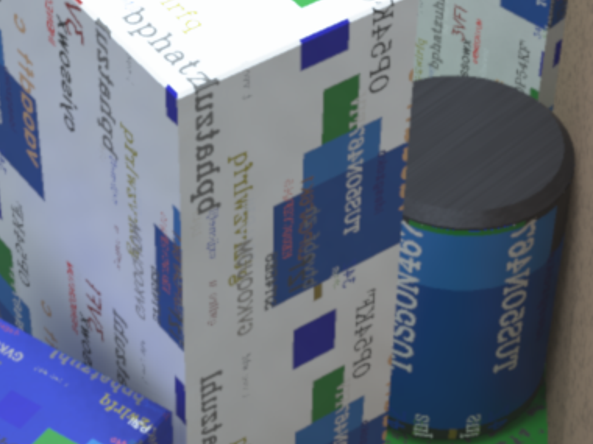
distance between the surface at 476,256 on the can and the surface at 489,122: 4.9 cm
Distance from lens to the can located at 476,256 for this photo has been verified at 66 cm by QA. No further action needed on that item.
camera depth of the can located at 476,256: 66 cm
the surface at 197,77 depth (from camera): 41.8 cm
